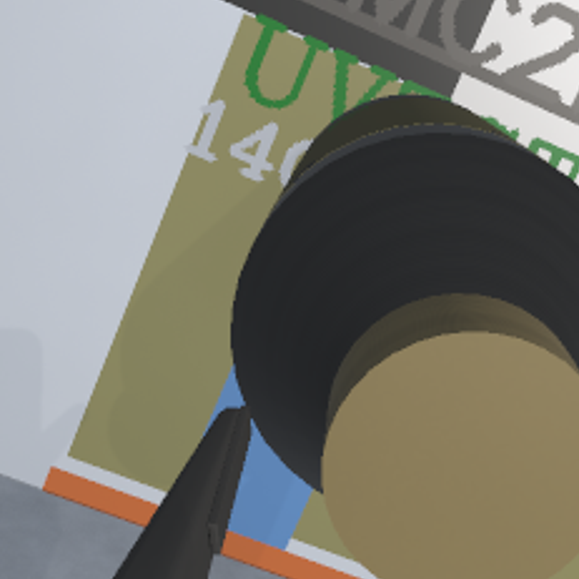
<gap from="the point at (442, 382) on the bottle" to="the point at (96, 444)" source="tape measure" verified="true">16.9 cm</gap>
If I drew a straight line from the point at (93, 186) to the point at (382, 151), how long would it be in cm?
11.8 cm

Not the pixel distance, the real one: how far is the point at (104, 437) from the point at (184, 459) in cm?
2.2 cm

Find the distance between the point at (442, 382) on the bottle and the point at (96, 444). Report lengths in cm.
16.9 cm

